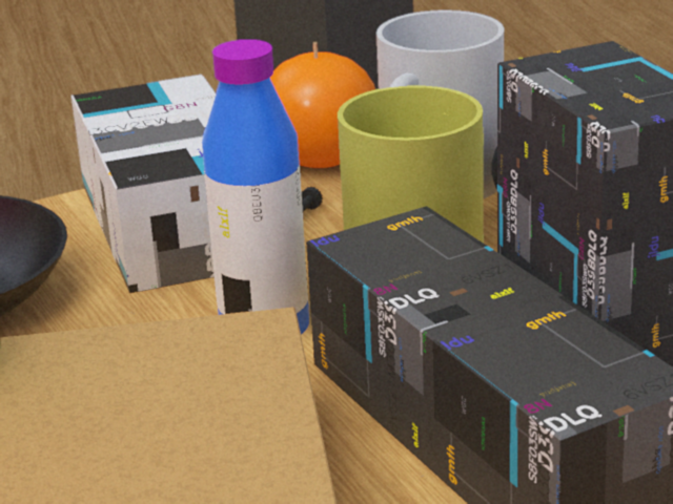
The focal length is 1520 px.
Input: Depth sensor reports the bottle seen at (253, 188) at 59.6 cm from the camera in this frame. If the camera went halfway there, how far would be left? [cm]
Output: 29.8 centimetres
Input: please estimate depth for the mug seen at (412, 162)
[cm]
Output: approximately 63.1 centimetres
